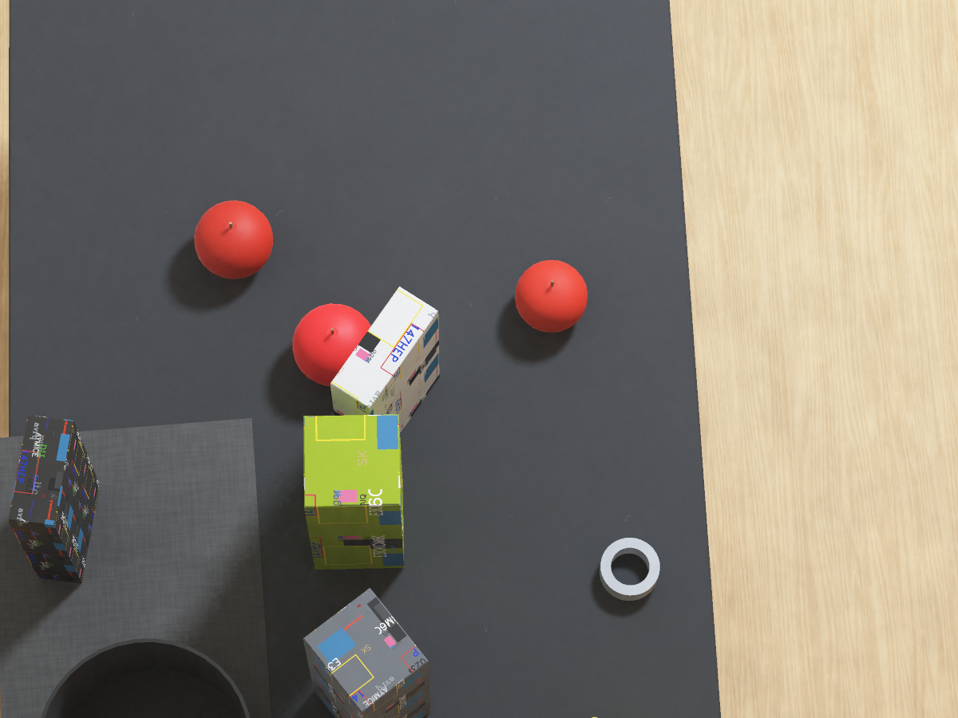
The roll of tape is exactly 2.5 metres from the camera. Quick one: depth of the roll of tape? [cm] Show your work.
Distance from the camera = 250.0 cm (from the question)
Answer: 250.0 cm
